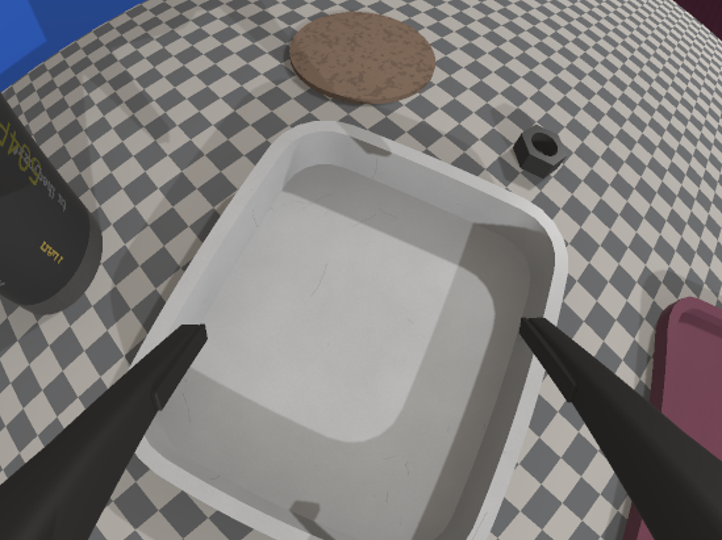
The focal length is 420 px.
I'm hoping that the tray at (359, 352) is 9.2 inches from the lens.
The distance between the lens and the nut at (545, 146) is 8.8 inches.
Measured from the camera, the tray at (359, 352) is 6.7 inches away.
